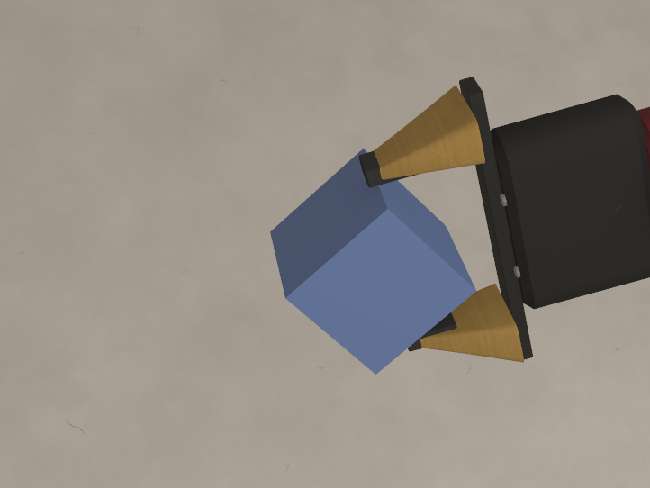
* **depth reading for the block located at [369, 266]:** 514 millimeters
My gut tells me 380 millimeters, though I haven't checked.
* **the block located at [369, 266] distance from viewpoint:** 514 millimeters
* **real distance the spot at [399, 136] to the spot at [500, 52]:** 278 millimeters
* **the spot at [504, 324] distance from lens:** 551 millimeters
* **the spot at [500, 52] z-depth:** 784 millimeters
